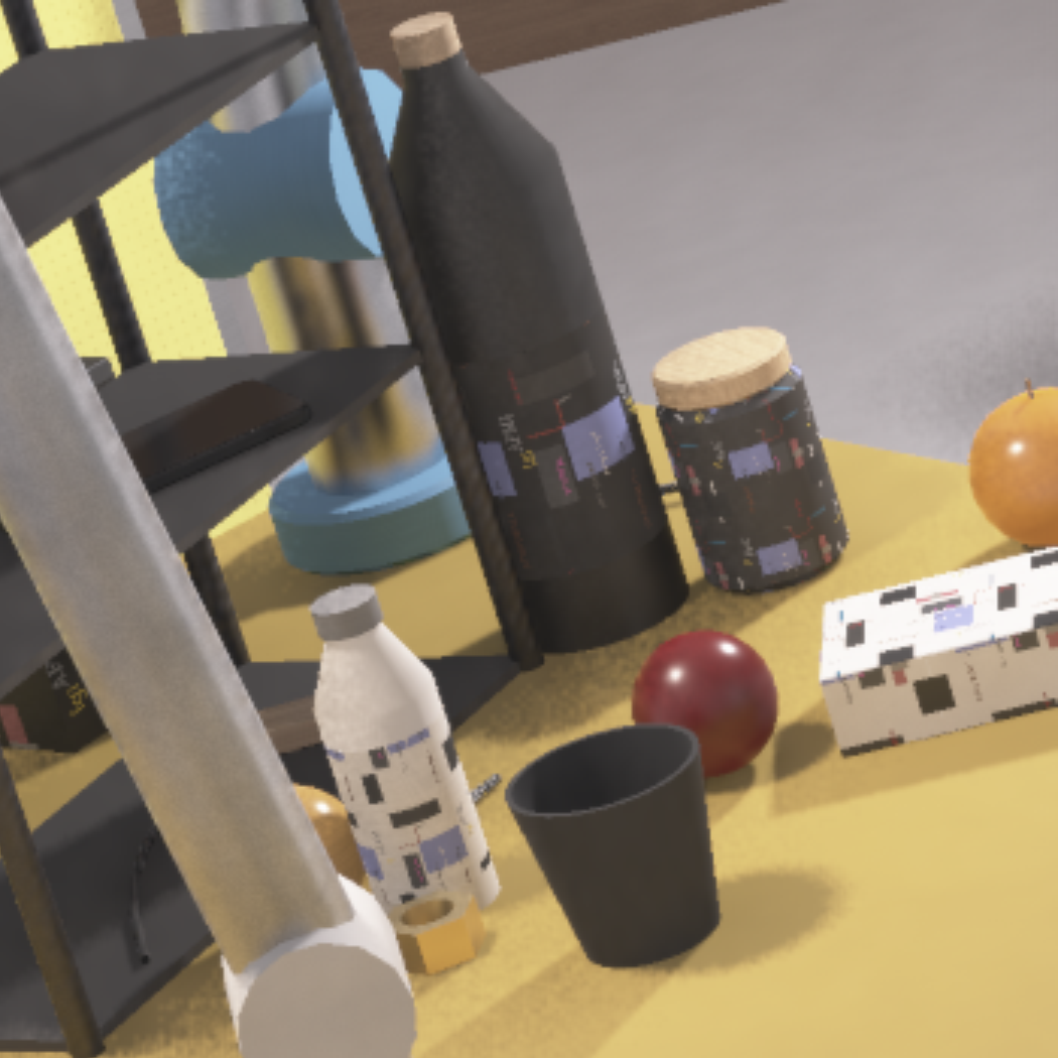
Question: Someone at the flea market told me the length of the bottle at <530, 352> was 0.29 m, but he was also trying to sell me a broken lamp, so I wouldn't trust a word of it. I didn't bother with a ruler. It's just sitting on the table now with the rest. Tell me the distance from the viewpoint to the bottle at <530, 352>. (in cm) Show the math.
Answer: Actual size ≈ 31.8 cm
Opposite edges: (429, 17), (624, 640)
Apparent size = √((624 - 429)² + (640 - 17)²) = 653 px
Focal length ≈ 6640 px
Distance = focal length × actual size / apparent size = 6640 × 31.8 / 653 = 323.4 cm
